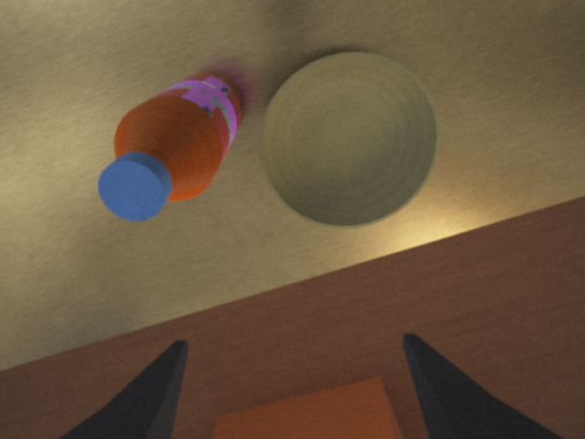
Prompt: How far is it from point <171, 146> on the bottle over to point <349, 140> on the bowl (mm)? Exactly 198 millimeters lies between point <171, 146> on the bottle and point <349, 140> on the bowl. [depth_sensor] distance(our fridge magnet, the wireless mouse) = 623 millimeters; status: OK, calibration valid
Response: 198

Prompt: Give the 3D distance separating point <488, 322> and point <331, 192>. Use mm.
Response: 1450

